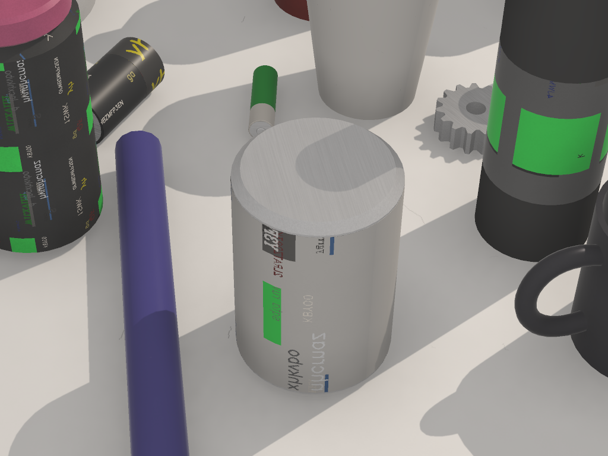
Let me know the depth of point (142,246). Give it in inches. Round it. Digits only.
26
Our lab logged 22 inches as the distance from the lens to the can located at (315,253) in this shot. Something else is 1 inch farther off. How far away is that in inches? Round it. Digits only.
23
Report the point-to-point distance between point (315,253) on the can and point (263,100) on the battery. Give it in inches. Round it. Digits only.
9
